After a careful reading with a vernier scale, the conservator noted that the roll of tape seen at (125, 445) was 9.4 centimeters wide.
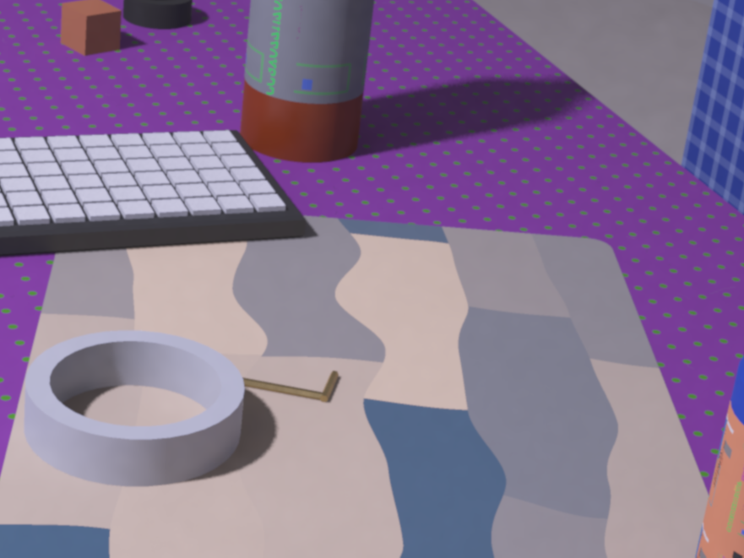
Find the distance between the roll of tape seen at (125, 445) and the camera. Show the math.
Real span ≈ 9.4 cm (from the question)
Edge pixels: (24, 404), (242, 412)
Span in the image = √((242 − 24)² + (412 − 404)²) = 218 px
Focal length ≈ 1780 px
Distance = focal length × real span ÷ span in the image = 1780 × 9.4 ÷ 218 = 76.8 cm
